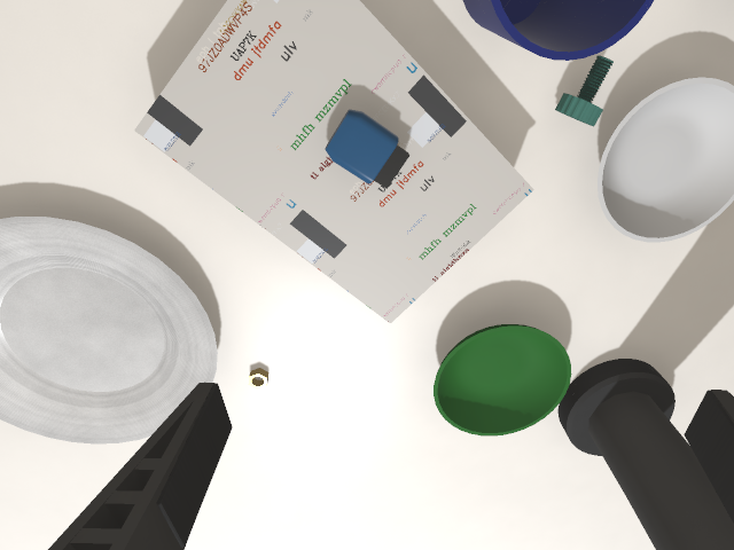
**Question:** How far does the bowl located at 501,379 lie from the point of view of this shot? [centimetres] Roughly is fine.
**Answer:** 35 centimeters

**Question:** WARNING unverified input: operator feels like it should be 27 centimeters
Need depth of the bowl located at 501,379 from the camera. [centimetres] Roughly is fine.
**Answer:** 35 centimeters

